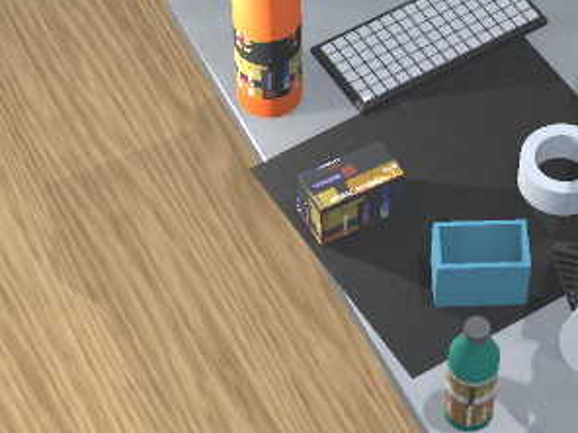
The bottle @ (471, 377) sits 2.44 meters from the camera.
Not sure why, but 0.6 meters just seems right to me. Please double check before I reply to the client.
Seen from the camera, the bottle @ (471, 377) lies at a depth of 2.44 meters.
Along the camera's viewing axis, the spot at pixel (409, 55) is 2.87 meters out.
